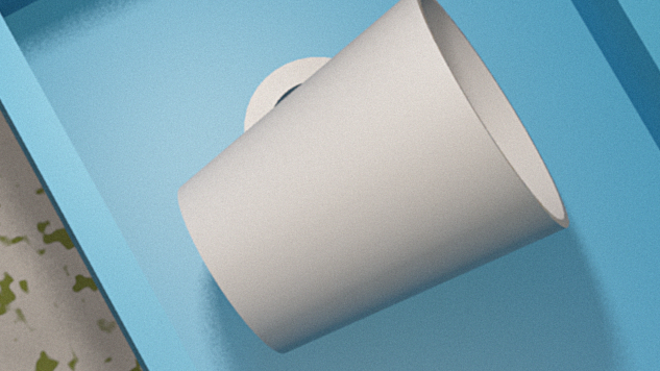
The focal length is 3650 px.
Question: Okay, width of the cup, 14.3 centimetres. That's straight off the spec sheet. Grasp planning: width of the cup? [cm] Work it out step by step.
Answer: True span = 14.3 cm (as stated)
No estimate is needed, so the answer is 14.3 cm.
